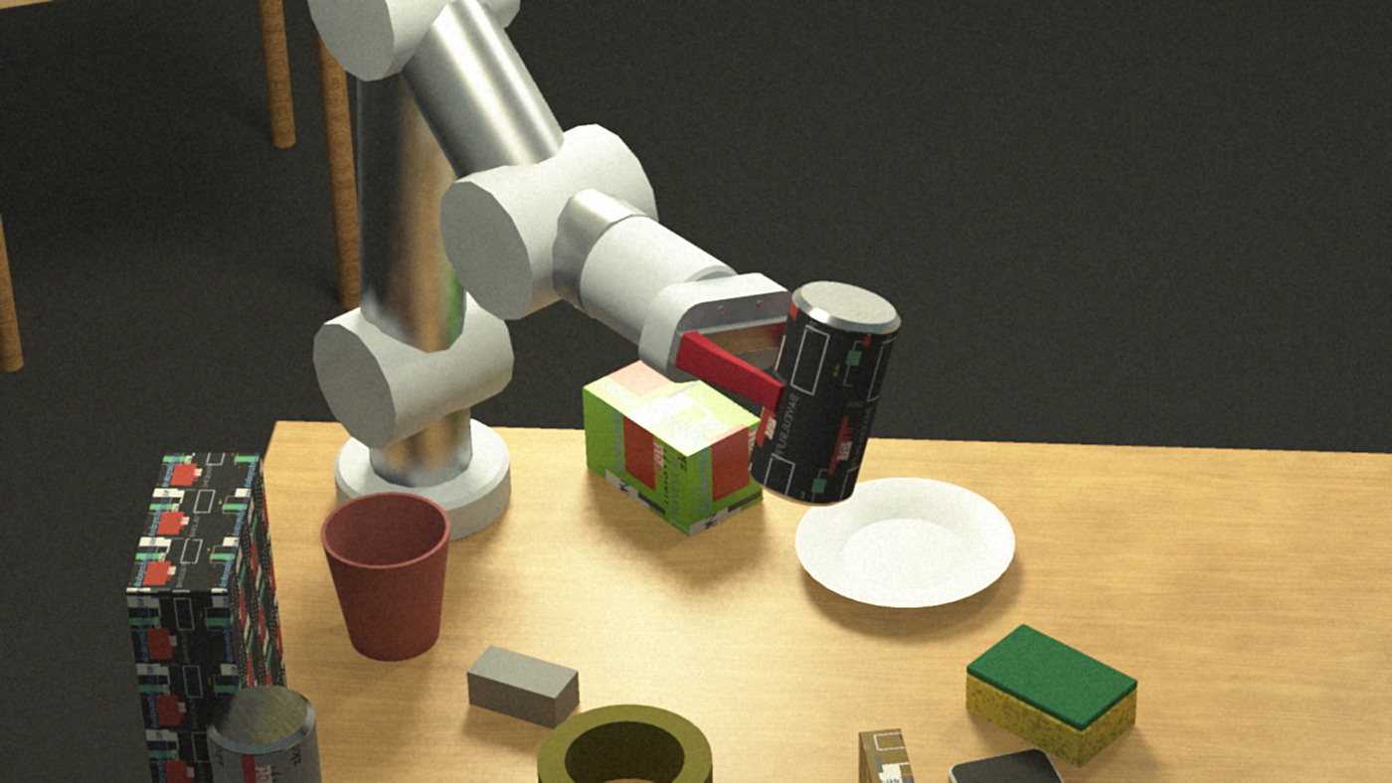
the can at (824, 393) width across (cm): 6
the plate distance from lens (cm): 251
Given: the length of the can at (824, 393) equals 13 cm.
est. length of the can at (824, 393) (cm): 13
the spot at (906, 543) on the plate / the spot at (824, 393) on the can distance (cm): 41
